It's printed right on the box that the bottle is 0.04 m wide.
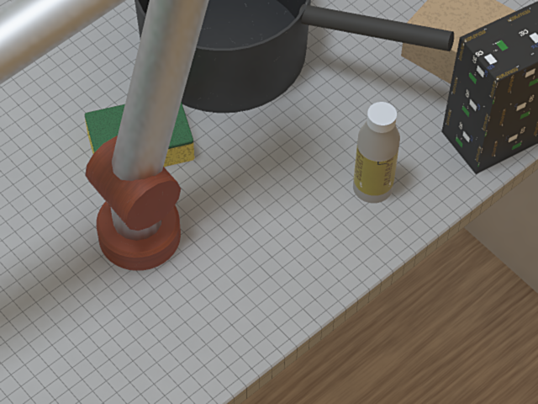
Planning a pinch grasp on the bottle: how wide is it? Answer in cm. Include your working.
True span ≈ 4.0 cm (your figure)
So the width is 4.0 cm.
